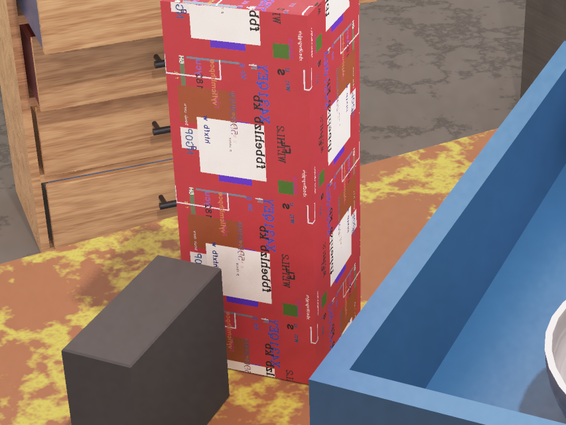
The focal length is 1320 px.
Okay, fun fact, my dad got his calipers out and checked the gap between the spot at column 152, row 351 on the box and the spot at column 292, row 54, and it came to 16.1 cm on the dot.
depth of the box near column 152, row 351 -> 64.4 cm
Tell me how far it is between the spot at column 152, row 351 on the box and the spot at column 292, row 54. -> 16.1 cm
